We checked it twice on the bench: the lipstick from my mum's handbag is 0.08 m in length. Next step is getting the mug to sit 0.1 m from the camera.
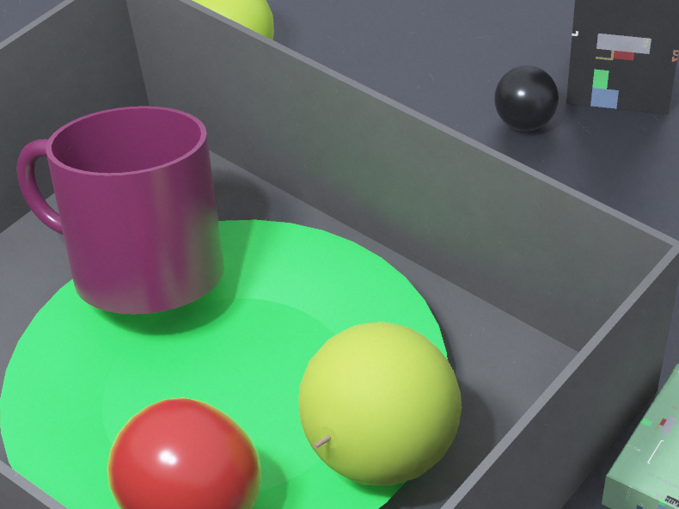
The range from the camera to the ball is 0.88 m.
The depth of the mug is 0.72 m.
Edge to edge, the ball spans 0.04 m.
